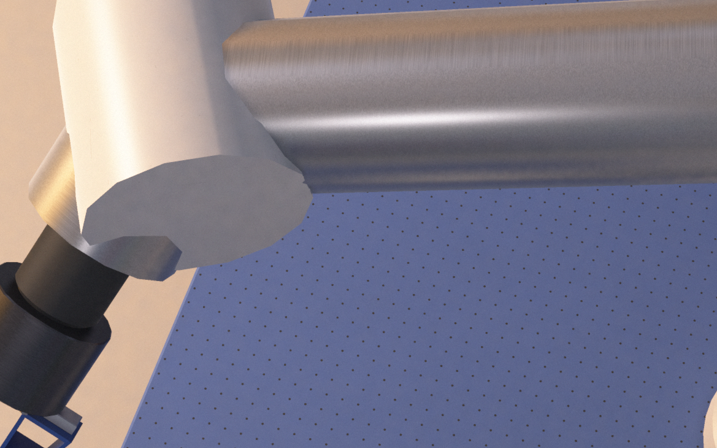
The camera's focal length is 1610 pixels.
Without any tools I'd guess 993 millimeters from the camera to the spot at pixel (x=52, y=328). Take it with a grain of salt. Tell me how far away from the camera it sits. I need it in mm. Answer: Approximately 756 millimeters
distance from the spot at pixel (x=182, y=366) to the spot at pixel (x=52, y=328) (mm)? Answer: Approximately 304 millimeters
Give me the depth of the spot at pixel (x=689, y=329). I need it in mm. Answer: Approximately 1077 millimeters
